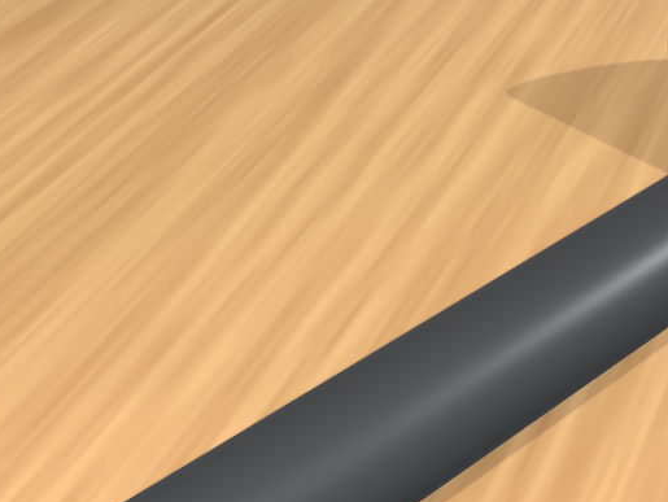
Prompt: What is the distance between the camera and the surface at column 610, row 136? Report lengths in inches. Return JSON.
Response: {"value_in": 12.2}

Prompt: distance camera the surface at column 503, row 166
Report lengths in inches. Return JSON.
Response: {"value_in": 11.9}

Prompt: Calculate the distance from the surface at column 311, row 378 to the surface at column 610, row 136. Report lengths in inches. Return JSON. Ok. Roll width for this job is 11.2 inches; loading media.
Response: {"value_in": 4.3}

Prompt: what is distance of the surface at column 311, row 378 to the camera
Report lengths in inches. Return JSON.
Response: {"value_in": 9.6}

